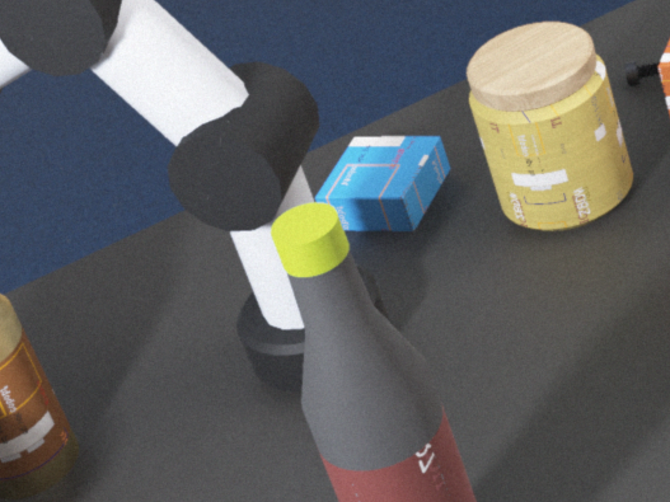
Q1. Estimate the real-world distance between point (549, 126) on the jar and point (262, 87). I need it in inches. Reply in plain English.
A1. It comes to 6.9 inches.

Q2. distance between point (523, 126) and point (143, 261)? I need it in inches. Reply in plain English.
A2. They're about 11.4 inches apart.

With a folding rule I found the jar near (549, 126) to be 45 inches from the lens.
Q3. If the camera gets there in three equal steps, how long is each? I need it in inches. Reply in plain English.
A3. That would be 15 inches.

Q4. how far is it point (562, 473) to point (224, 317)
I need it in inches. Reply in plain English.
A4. It comes to 10.9 inches.

